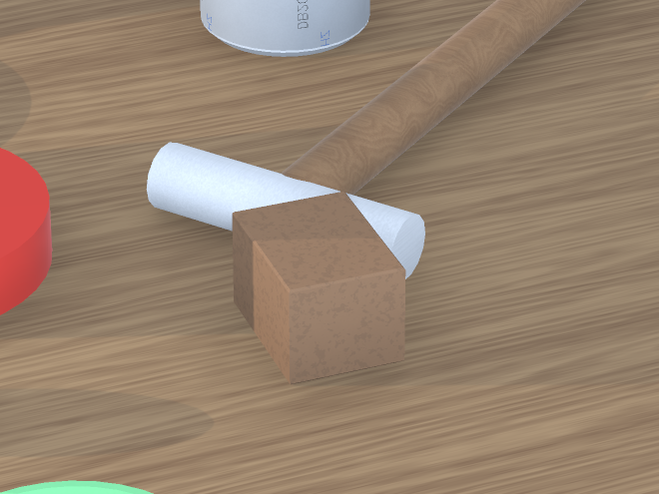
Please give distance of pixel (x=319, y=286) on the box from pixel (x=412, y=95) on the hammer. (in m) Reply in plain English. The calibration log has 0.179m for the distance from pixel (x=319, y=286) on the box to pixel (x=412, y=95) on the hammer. Straight line: 0.179m.
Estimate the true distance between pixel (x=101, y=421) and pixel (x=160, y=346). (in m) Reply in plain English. It comes to 0.053m.
